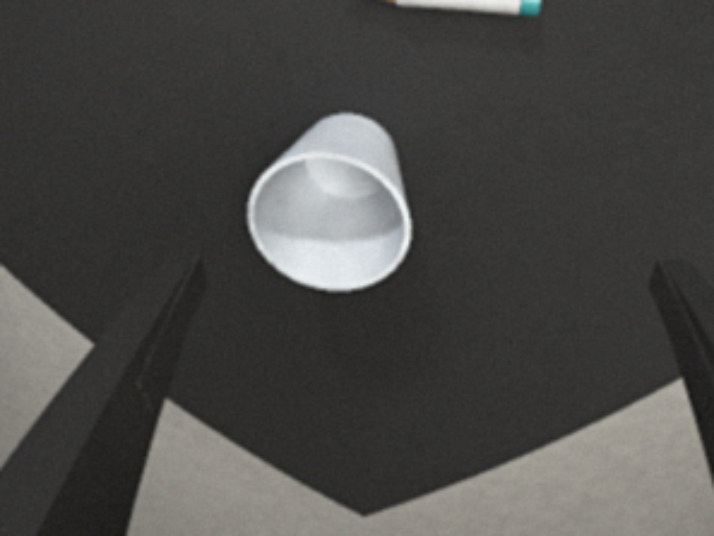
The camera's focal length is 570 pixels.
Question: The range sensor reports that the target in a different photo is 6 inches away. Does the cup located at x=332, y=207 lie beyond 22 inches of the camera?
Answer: Nope

